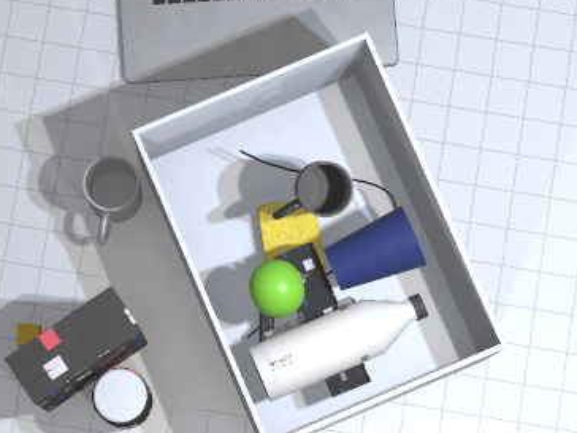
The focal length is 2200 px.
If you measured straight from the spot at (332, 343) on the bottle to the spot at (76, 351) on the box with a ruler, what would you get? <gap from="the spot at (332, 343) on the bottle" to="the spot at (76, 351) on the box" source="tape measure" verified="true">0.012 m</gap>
0.012 m can't be right. It looks like about 0.3 m.

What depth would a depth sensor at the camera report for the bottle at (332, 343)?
2.58 m.

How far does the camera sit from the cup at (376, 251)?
2.59 m.

